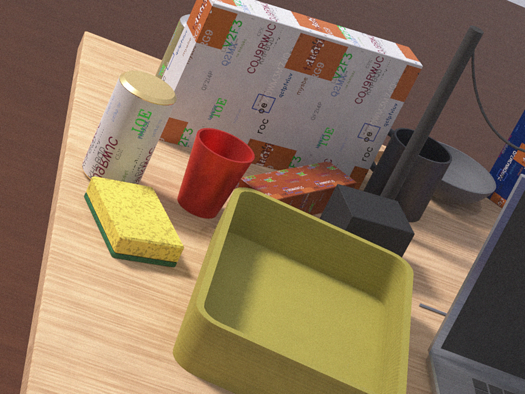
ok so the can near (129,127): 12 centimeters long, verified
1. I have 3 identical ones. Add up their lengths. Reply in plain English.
Going by the figure you gave, it's 36 centimeters.
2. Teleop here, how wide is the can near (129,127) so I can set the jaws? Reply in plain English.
6 centimeters
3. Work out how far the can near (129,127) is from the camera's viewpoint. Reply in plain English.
162 centimeters from the camera.
